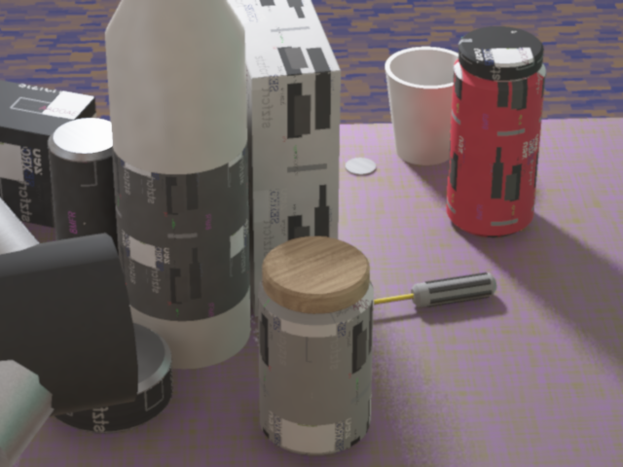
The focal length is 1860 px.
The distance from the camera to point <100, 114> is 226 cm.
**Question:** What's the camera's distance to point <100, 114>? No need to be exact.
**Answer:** 226 cm

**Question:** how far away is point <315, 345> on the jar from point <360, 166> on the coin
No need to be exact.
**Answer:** 27 cm

